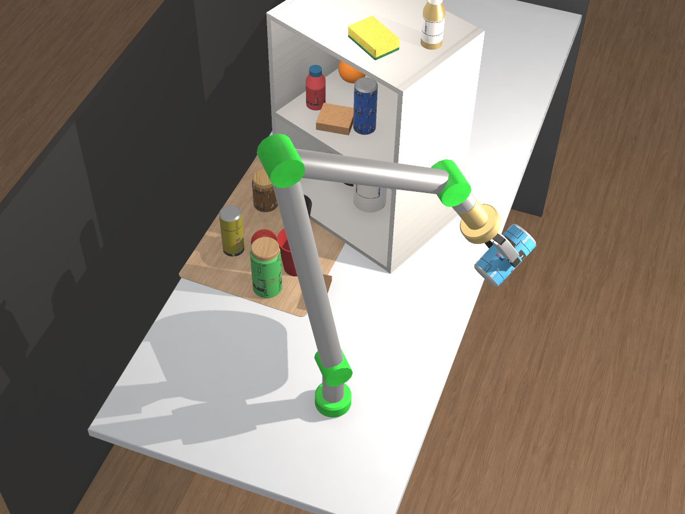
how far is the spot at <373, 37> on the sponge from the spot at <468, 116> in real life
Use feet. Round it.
1 foot
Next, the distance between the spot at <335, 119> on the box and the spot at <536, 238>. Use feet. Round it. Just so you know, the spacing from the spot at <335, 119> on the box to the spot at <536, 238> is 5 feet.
5 feet
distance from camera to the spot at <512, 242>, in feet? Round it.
7 feet
